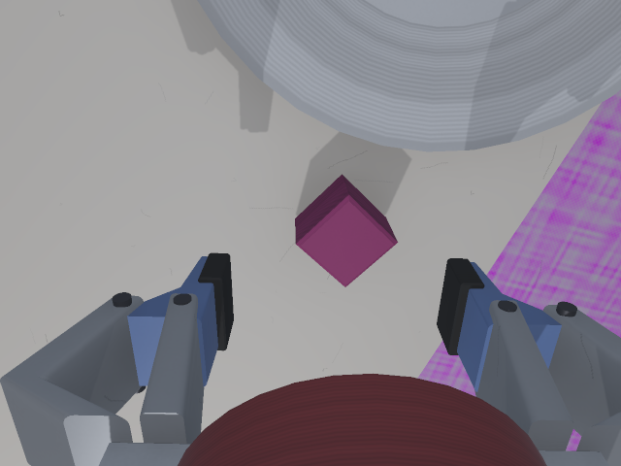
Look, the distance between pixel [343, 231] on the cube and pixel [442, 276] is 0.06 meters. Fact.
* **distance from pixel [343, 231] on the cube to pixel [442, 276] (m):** 0.06
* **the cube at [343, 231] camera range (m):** 0.16
